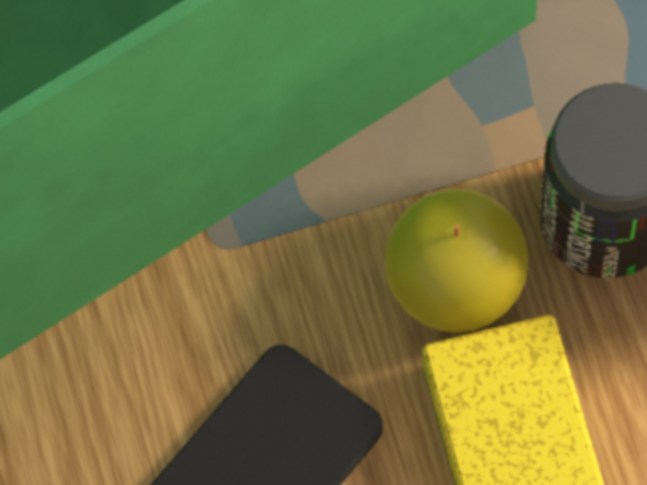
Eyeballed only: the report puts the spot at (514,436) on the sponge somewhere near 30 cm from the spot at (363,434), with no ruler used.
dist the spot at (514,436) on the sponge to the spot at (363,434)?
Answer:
7.8 cm
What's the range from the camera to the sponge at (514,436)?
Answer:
127.2 cm
